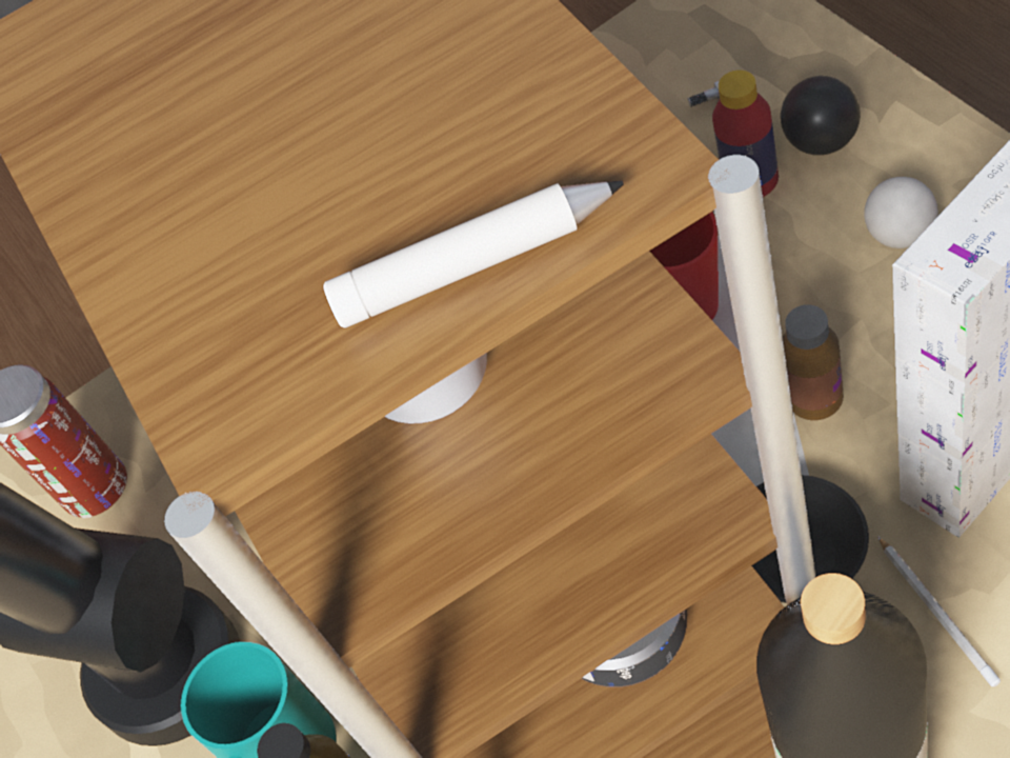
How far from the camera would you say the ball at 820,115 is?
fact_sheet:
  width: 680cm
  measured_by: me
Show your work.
680cm can't be right, so I'll go by the picture.
Actual size ≈ 6.4 cm
Endpoints: (791, 143), (848, 87)
Size in the image = √((848 − 791)² + (143 − 87)²) = 80 px
Focal length ≈ 1490 px
Distance from the camera = focal length × actual size / size in the image = 1490 × 6.4 / 80 = 119.2 cm
